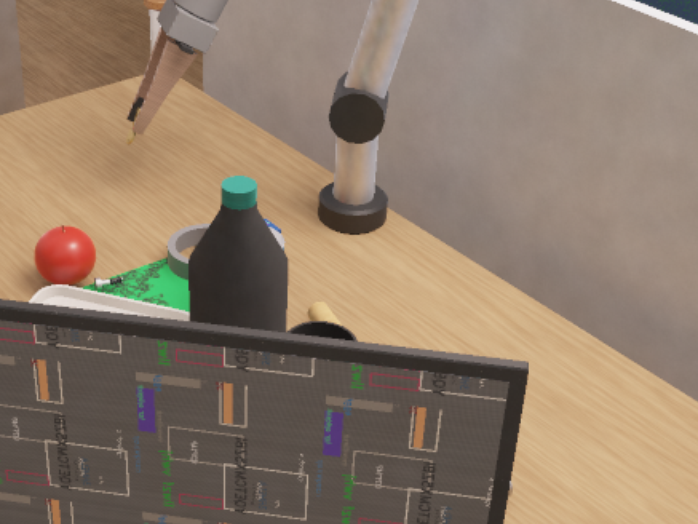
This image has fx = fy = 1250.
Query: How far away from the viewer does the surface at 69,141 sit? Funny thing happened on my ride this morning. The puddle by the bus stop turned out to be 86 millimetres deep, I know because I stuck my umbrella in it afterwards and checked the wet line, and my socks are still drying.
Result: 1755 millimetres
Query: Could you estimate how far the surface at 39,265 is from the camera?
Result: 1423 millimetres
